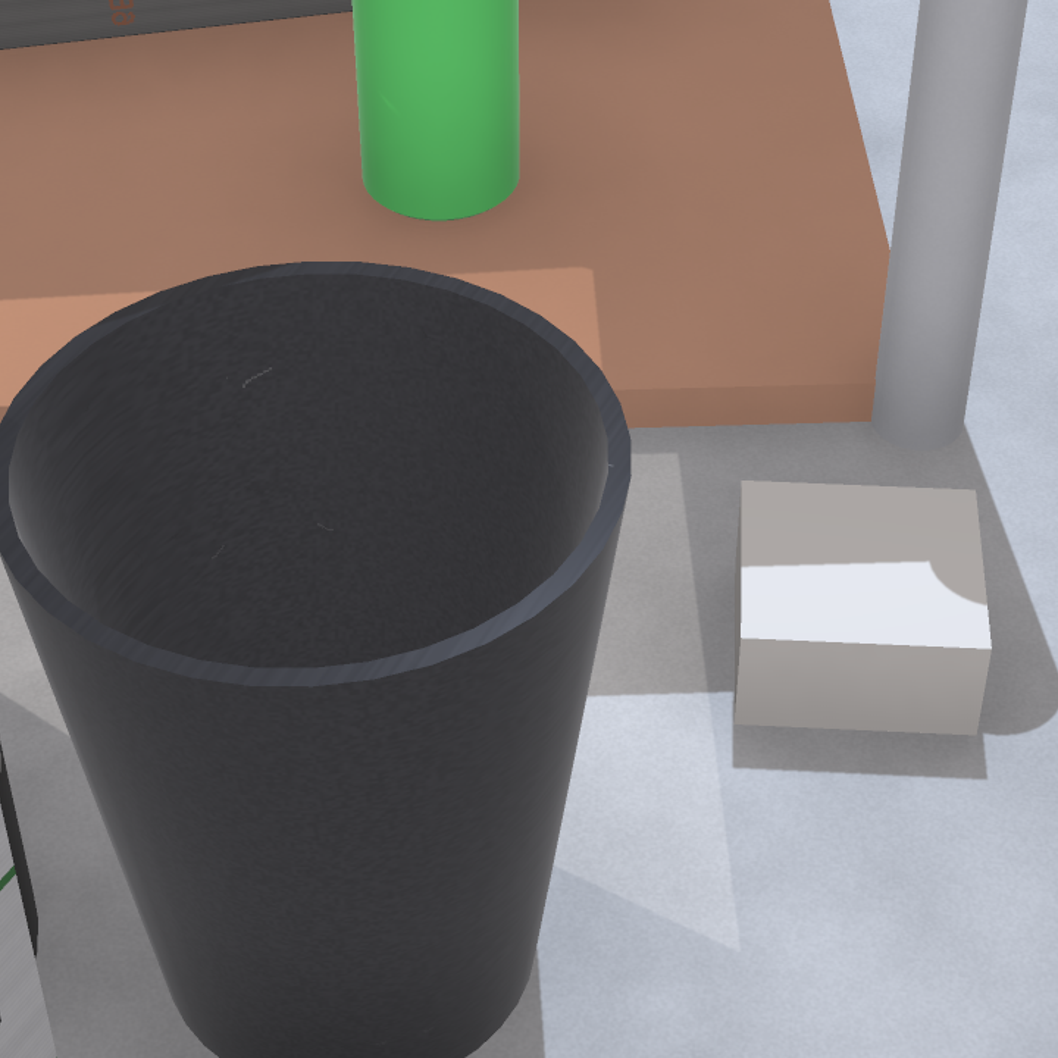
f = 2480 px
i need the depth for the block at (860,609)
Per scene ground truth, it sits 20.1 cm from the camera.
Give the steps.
Depth = 20.1 cm (as stated)
There's nothing to calculate: the depth is 20.1 cm.
